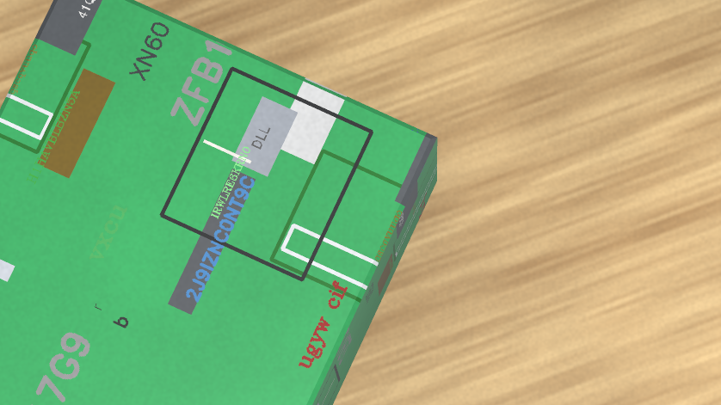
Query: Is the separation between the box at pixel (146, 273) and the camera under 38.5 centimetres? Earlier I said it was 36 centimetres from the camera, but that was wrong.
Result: no
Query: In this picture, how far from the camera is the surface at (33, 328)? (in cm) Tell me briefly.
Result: 48.3 centimetres, roughly.
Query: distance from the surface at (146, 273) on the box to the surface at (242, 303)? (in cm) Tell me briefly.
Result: About 1.6 centimetres, straight-line.
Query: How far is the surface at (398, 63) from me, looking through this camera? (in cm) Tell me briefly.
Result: Approximately 53.5 centimetres.
